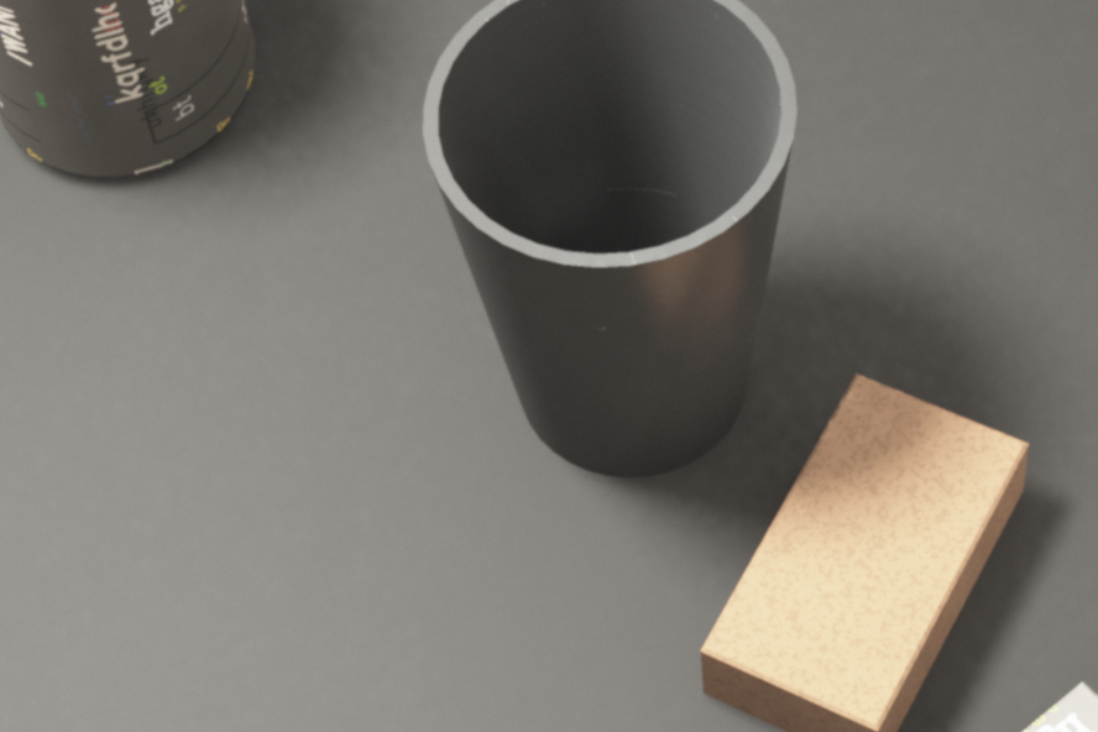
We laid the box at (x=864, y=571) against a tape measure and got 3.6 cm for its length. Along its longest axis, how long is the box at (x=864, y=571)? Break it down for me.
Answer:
True span: about 3.6 cm, as given
No estimate is needed, so the answer is 3.6 cm.
